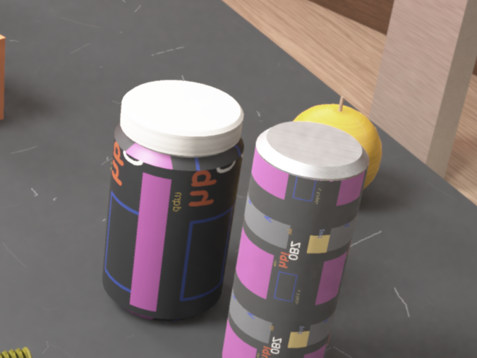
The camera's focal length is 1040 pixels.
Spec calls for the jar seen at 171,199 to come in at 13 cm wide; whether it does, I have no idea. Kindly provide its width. 6.7 cm
